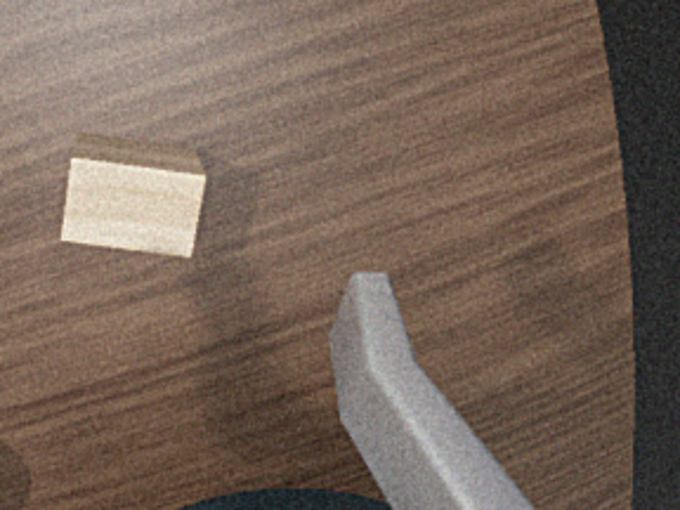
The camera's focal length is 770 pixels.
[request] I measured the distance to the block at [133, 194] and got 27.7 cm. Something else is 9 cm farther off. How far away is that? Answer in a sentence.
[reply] It works out to 36.7 cm.
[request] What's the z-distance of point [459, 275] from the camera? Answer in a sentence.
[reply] The depth is 38 cm.
